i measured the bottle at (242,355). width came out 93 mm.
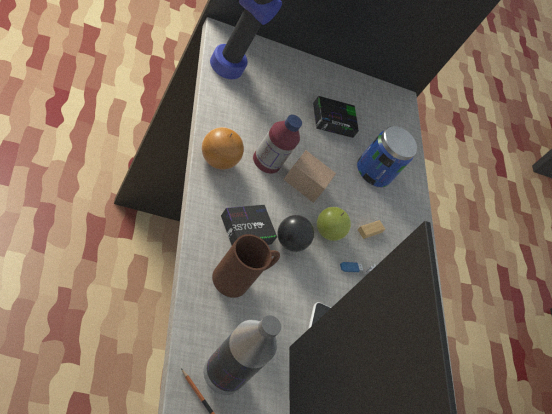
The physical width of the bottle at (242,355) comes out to 93 mm.
